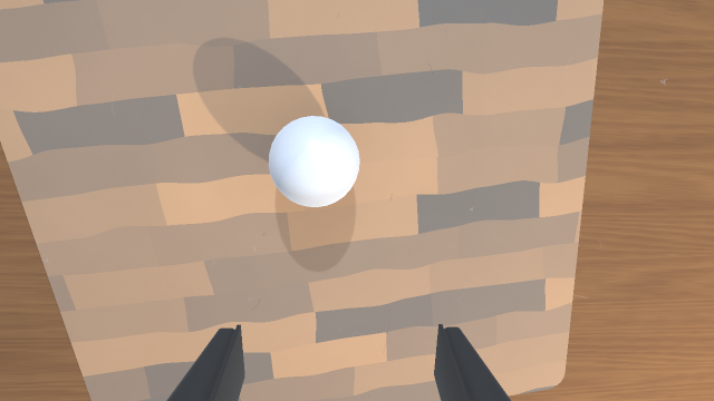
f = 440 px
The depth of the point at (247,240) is 24.1 centimetres.
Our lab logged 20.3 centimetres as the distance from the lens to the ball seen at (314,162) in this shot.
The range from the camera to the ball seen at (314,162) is 20.3 centimetres.
